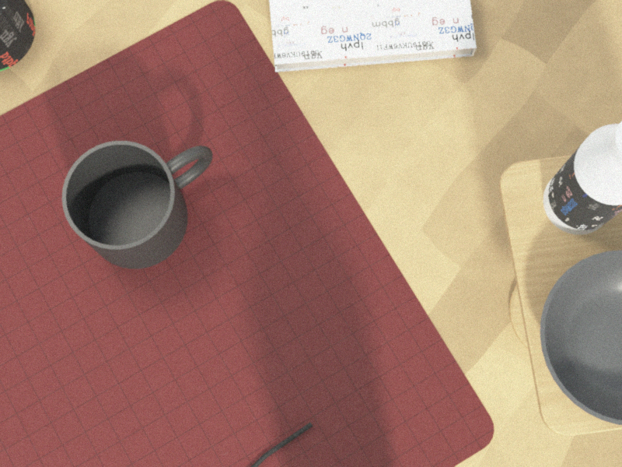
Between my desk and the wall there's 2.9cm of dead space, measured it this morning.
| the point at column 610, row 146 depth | 53cm. |
